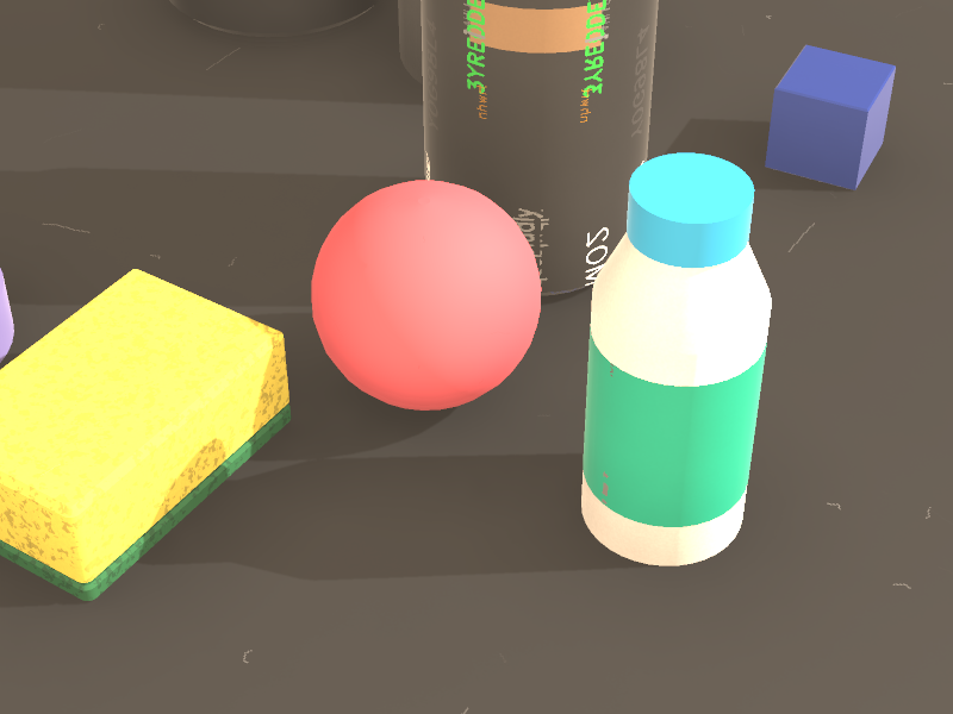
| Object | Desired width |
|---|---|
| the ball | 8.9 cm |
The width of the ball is 6.5 cm.
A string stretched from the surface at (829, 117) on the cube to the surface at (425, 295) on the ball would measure 19 cm.
